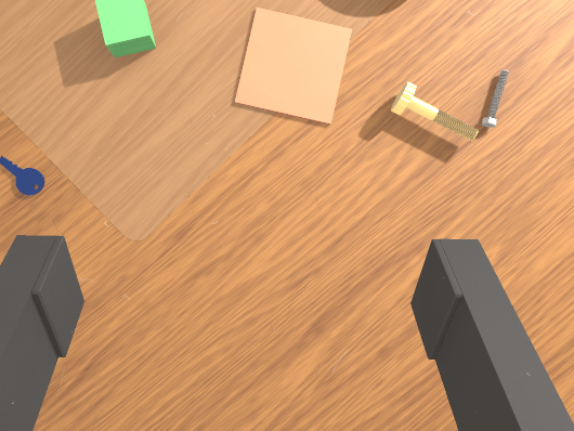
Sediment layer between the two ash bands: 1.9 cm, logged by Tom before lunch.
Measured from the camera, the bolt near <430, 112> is 37.4 cm away.
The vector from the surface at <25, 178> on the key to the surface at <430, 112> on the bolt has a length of 30.8 cm.
